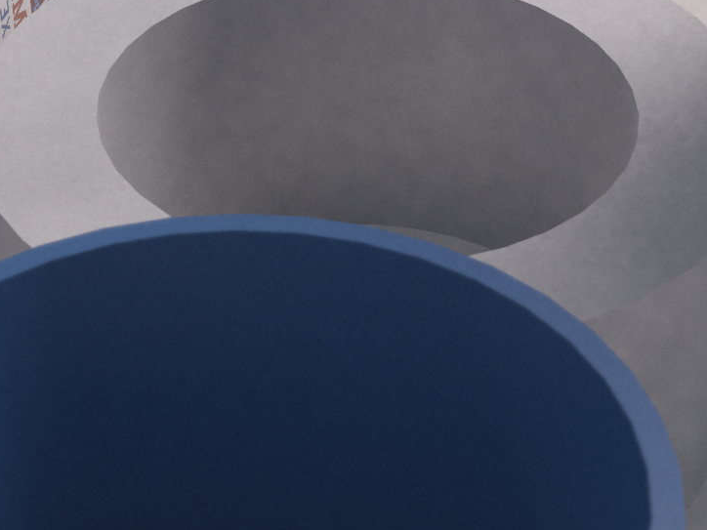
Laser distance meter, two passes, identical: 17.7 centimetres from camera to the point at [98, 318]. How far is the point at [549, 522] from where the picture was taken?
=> 17.1 centimetres
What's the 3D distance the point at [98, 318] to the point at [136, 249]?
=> 0.7 centimetres
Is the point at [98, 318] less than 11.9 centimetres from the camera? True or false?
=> false
